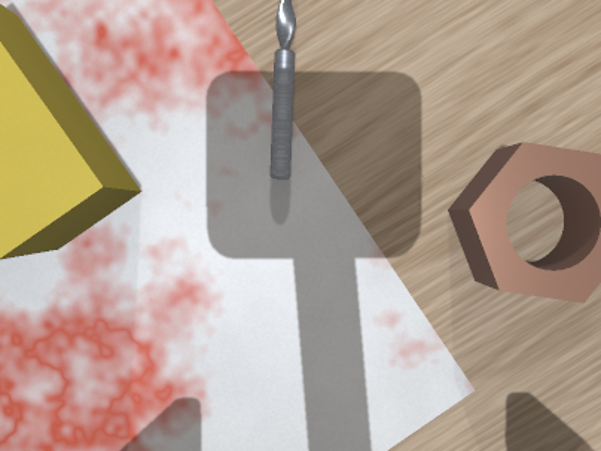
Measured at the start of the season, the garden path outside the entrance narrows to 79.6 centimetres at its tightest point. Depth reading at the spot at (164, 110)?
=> 16.8 centimetres
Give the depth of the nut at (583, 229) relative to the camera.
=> 16 centimetres
